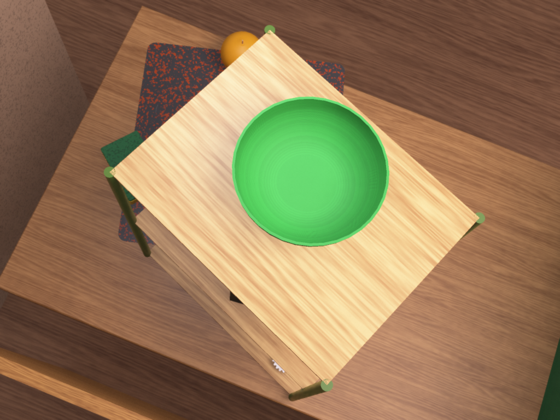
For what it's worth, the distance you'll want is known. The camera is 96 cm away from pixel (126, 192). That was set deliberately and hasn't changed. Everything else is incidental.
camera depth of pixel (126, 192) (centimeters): 96
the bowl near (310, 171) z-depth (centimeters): 65.7
